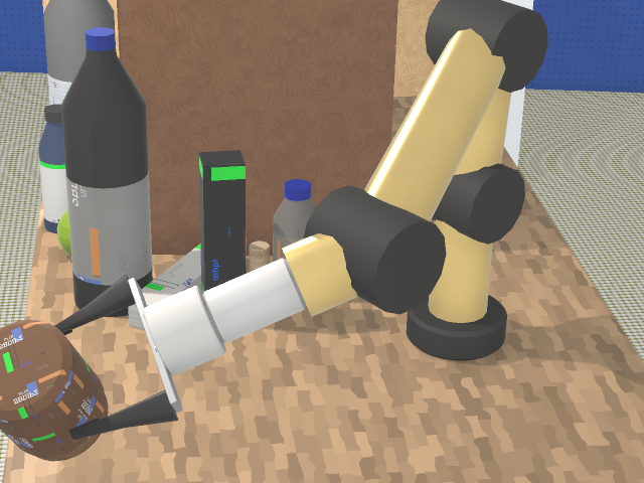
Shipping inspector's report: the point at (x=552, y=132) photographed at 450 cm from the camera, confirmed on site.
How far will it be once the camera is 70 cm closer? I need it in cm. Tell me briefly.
That would be 380 cm.

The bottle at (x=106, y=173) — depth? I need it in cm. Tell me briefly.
The bottle at (x=106, y=173) is at a depth of 140.1 cm.

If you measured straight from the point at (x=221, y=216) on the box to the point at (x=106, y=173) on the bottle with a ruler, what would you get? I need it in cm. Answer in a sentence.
The Euclidean distance from the point at (x=221, y=216) on the box to the point at (x=106, y=173) on the bottle measures 12.8 cm.

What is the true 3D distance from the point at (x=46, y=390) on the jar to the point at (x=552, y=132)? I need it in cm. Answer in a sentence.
The direct distance between the point at (x=46, y=390) on the jar and the point at (x=552, y=132) works out to 362.1 cm.

